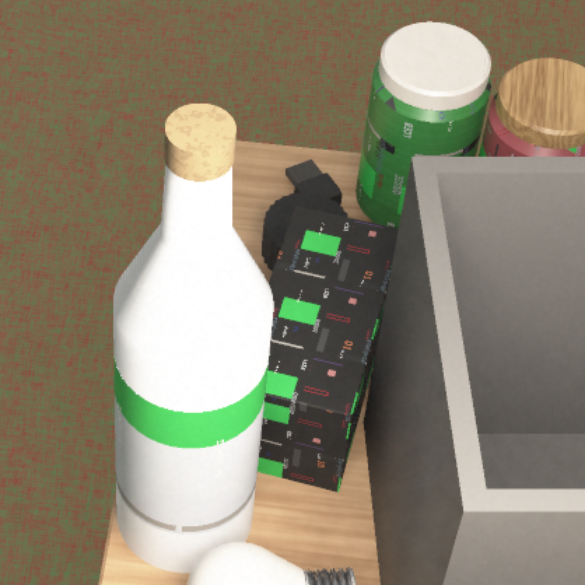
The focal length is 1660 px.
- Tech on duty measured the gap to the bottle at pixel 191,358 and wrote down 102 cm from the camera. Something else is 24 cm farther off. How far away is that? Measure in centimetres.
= 126
